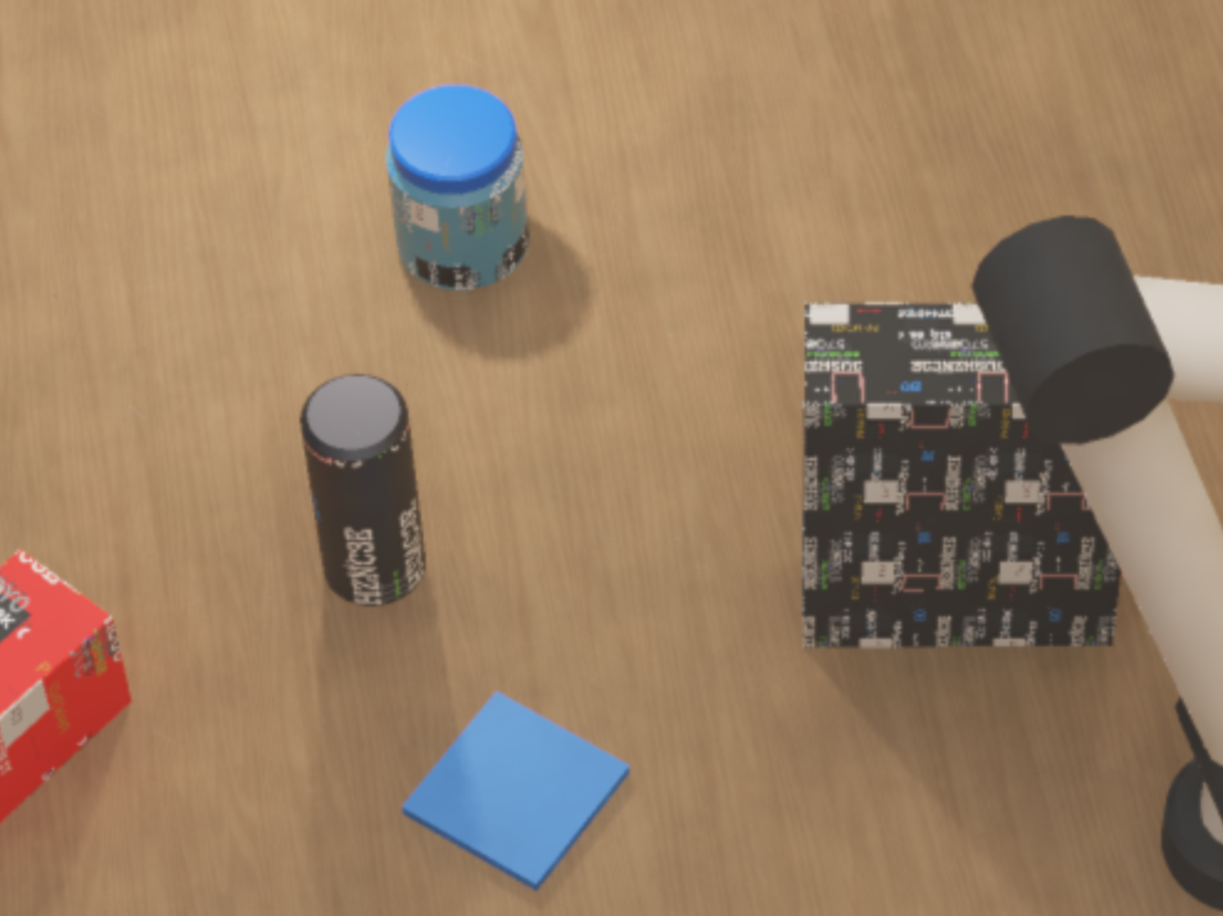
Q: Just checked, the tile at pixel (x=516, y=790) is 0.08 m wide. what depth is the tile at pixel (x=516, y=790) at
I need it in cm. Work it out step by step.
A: Physical size = 8.0 cm (given)
Opposite edges: (448, 751), (584, 829)
Size in pixels = √((584 - 448)² + (829 - 751)²) = 157 px
Focal length ≈ 4040 px
Distance = focal length · physical size / size in pixels = 4040 · 8.0 / 157 = 205.9 cm
